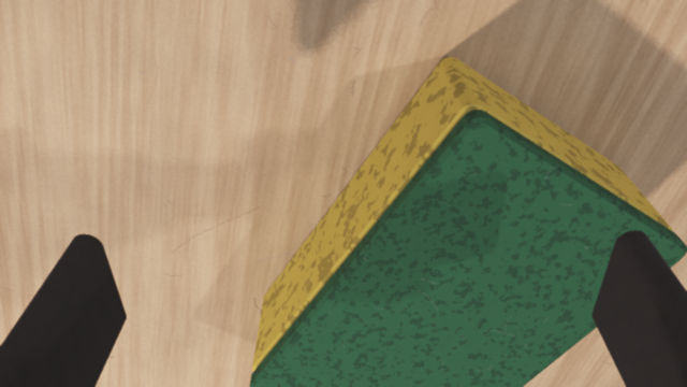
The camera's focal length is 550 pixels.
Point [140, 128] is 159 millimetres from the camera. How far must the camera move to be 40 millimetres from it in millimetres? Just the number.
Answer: 119
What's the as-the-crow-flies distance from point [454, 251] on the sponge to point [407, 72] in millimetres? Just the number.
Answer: 51
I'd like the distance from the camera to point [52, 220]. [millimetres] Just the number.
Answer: 176
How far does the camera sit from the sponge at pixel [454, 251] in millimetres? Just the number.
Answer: 133
